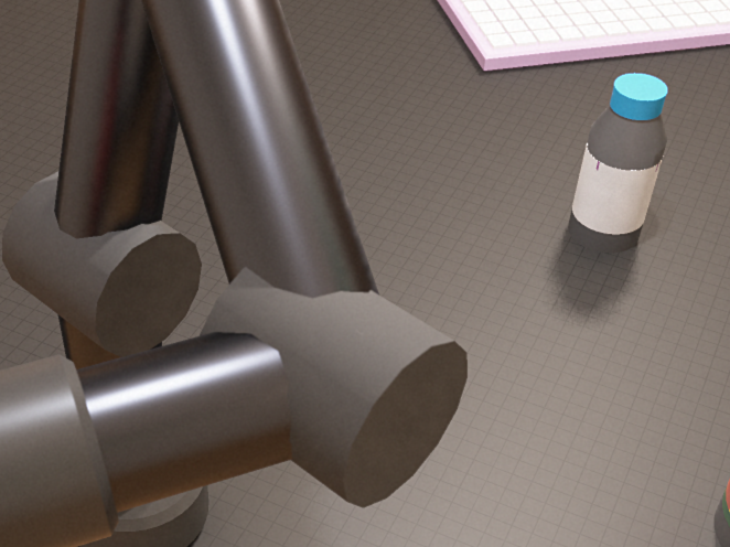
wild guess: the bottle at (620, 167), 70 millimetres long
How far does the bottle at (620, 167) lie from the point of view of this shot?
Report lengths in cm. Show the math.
True span ≈ 11.1 cm
Endpoints: (596, 251), (645, 75)
Span in the image = √((645 − 596)² + (251 − 75)²) = 183 px
Focal length ≈ 1100 px
Depth = focal length × true span ÷ span in the image = 1100 × 11.1 ÷ 183 = 66.7 cm
